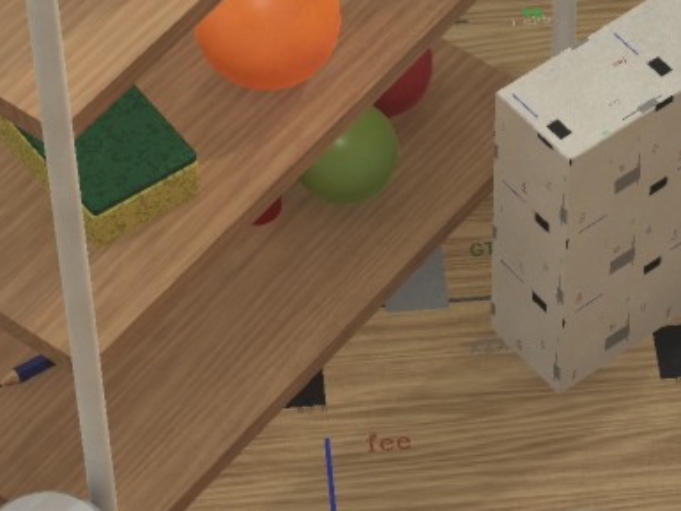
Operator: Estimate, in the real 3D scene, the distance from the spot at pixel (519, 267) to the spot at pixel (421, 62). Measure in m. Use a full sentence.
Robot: A string stretched from the spot at pixel (519, 267) to the spot at pixel (421, 62) would measure 0.2 m.
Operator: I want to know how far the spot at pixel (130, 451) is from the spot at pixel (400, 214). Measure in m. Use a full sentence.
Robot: From the spot at pixel (130, 451) to the spot at pixel (400, 214) it is 0.2 m.
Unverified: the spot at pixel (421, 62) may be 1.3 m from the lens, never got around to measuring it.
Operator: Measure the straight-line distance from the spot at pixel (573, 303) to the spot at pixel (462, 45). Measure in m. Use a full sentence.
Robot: The straight-line distance between the spot at pixel (573, 303) and the spot at pixel (462, 45) is 0.3 m.
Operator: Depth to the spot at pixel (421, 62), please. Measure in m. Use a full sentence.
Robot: The range from the camera to the spot at pixel (421, 62) is 2.2 m.
